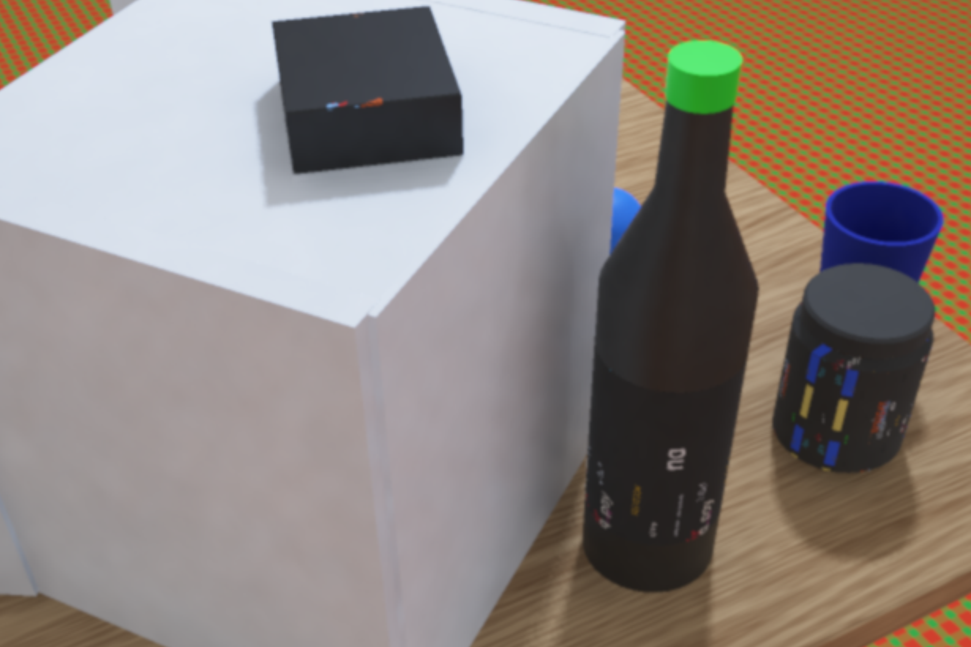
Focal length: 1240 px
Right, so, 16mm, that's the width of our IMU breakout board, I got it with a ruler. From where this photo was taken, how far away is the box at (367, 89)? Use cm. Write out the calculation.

Real span ≈ 7.0 cm
Opposite edges: (283, 97), (455, 78)
Span in the image = sqrt((455 - 283)^2 + (97 - 78)^2) = 173 px
Depth = focal length * real span / span in the image = 1240 * 7.0 / 173 = 50.2 cm
